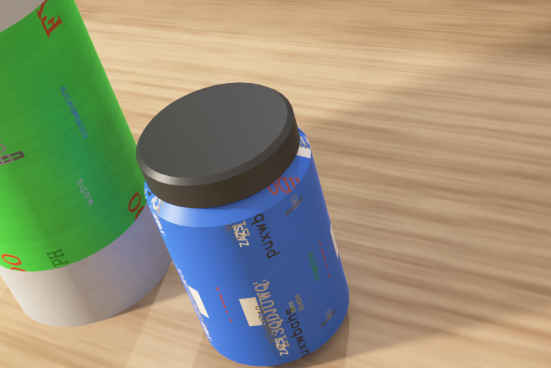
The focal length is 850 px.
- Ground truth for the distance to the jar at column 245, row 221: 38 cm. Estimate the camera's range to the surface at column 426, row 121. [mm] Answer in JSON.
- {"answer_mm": 580}
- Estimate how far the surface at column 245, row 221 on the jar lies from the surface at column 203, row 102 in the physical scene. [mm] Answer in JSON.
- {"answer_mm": 69}
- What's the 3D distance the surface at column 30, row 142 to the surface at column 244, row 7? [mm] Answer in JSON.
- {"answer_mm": 382}
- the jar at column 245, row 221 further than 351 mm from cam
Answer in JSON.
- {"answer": true}
